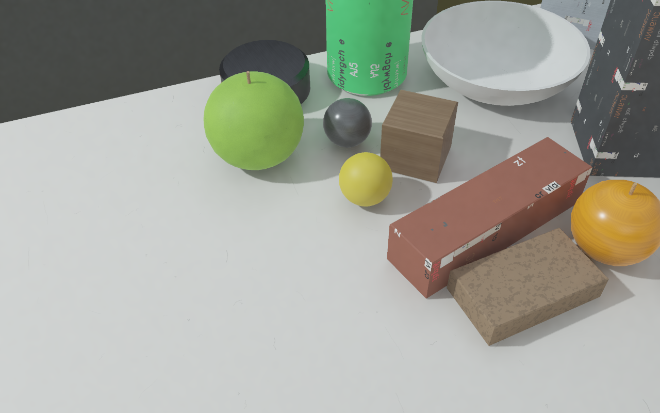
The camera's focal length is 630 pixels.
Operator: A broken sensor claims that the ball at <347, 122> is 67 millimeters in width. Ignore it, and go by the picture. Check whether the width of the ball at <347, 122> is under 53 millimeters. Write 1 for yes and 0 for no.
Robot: 1
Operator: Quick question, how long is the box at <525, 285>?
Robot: 97 millimeters
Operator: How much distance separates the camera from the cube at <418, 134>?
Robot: 500 millimeters
